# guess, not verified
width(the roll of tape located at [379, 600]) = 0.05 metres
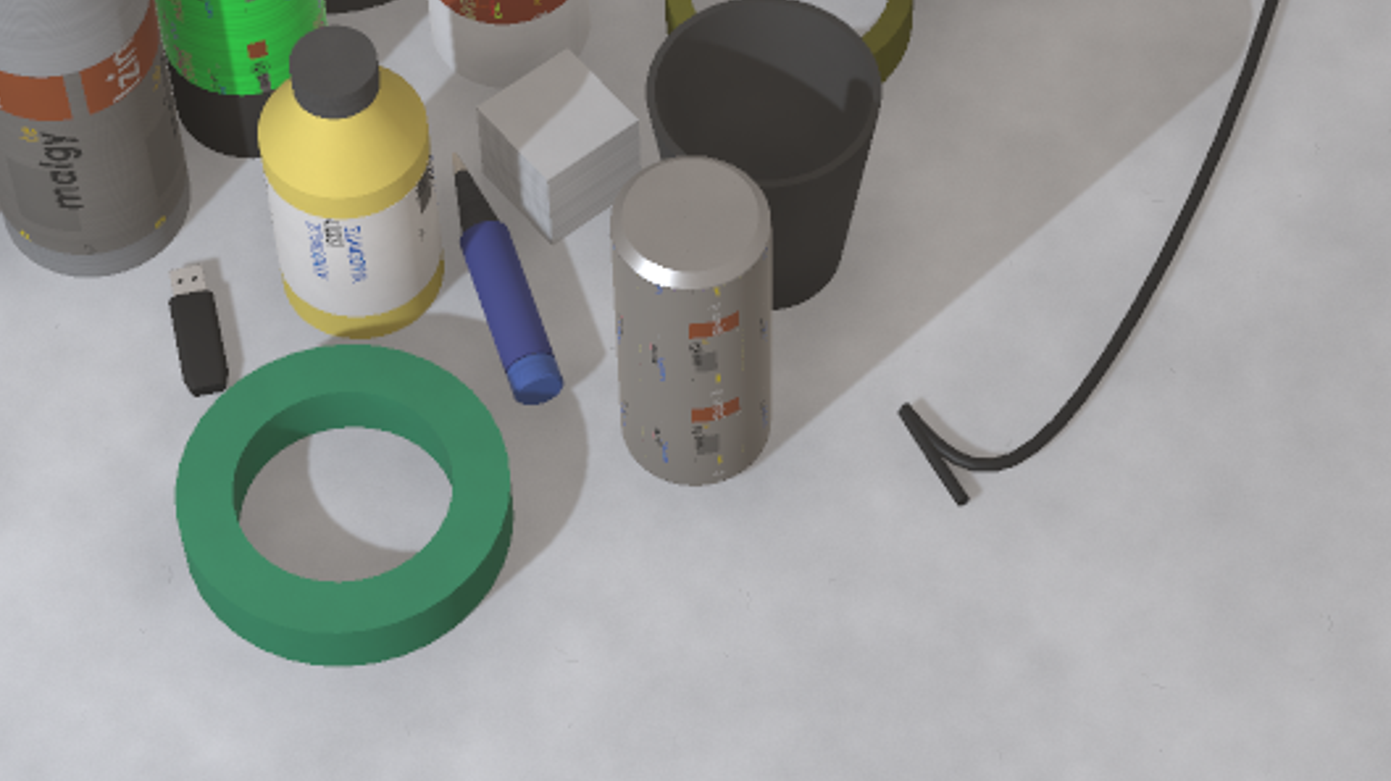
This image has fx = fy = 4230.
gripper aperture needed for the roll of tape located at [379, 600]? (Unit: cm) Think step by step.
Distance ~ 145.4 cm
Edges: (180, 521), (510, 488)
Size in the image = sqrt((510 - 180)**2 + (521 - 488)**2) = 332 px
True size = distance * size in the image / focal length = 145.4 * 332 / 4230 = 11.4 cm
